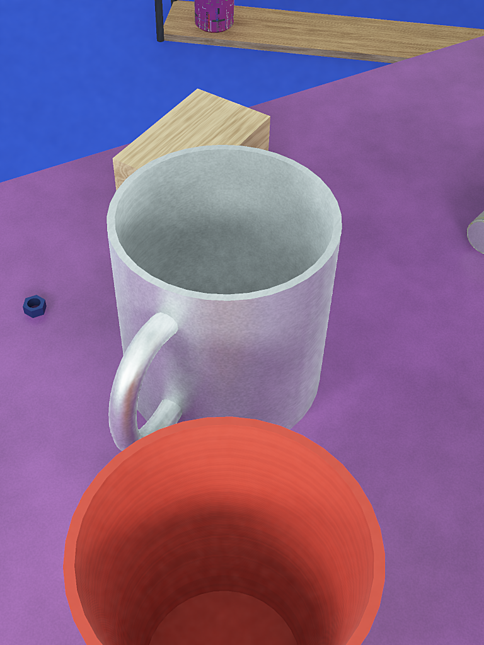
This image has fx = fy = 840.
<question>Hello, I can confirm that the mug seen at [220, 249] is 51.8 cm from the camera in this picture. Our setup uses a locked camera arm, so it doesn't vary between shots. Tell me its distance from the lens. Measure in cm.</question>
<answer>51.8 cm</answer>
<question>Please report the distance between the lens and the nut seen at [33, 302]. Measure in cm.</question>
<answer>About 54.7 cm</answer>
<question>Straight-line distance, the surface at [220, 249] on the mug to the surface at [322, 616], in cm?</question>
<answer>About 23.6 cm</answer>
